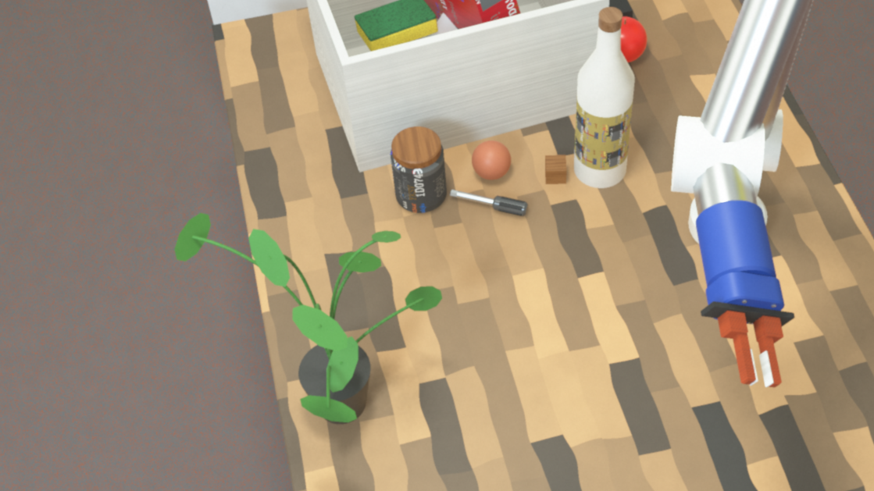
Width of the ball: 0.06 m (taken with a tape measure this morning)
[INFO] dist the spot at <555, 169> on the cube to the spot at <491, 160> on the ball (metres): 0.1
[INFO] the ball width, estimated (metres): 0.06
